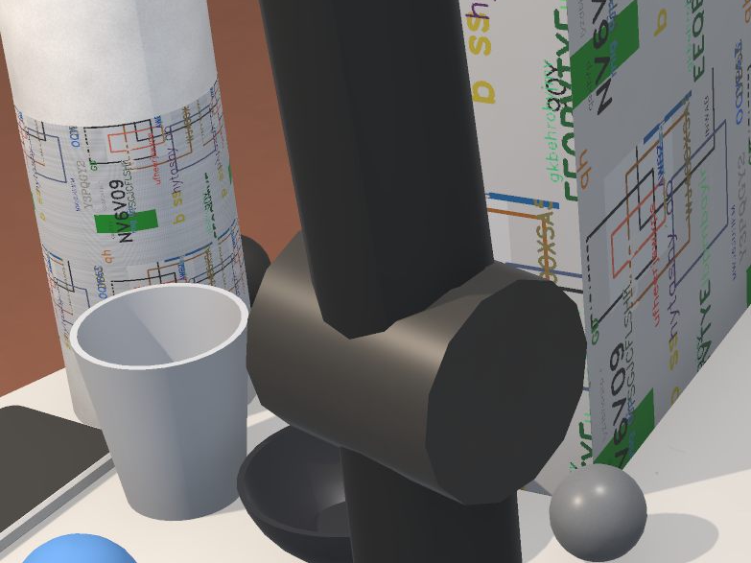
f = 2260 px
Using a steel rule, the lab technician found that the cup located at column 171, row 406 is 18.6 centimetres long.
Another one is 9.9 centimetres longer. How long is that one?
28.5 centimetres.
